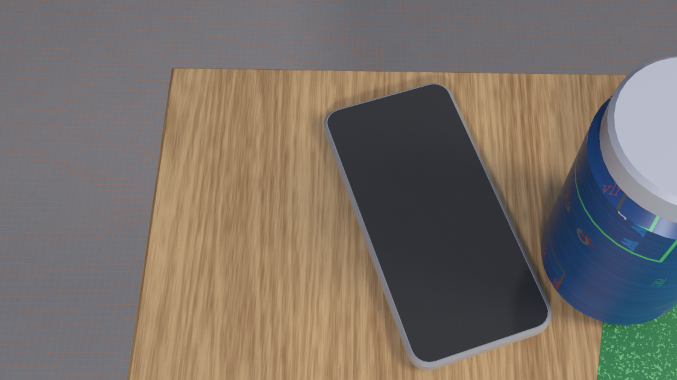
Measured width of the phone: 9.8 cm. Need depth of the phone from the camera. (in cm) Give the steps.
Actual size = 9.8 cm, as given
Endpoints: (367, 247), (499, 198)
Apparent size = √((499 - 367)² + (247 - 198)²) = 141 px
Focal length ≈ 810 px
Distance = focal length × actual size / apparent size = 810 × 9.8 / 141 = 56.3 cm
